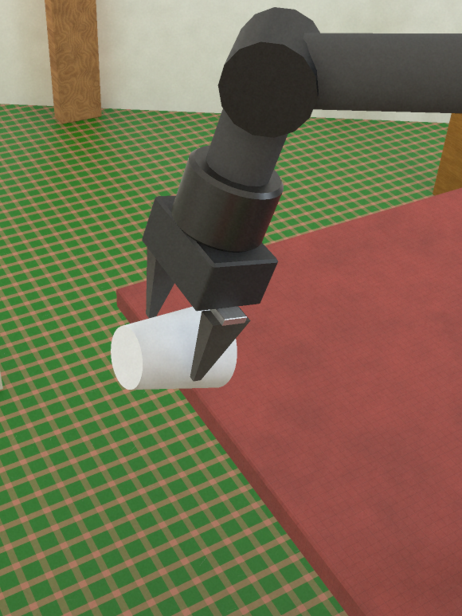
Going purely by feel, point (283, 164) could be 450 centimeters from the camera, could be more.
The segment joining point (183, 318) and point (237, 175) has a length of 14.4 centimeters.
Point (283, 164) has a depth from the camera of 321.7 centimeters.
